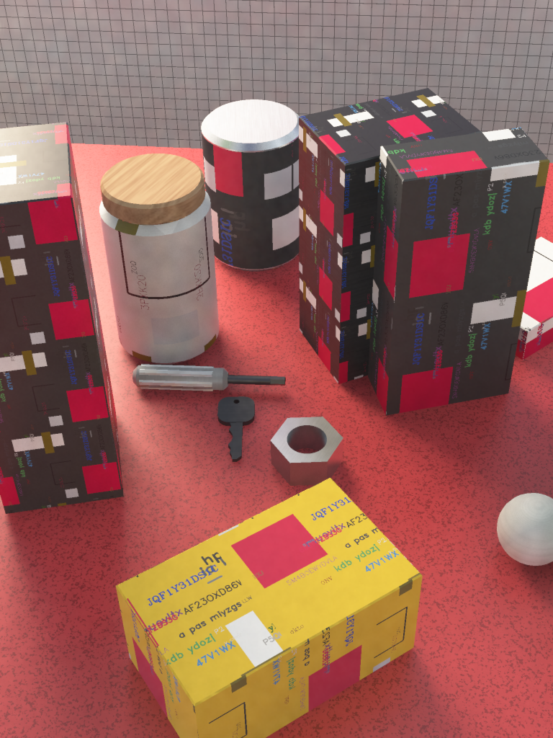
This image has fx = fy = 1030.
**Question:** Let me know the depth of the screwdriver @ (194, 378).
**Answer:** around 68.1cm

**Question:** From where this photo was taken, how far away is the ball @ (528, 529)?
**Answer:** around 55.2cm

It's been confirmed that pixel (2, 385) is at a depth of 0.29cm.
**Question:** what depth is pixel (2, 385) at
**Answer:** About 54.7cm, going by the photo. Is 0.29cm a typo?

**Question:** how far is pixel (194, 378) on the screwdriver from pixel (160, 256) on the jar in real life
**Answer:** around 8.6cm

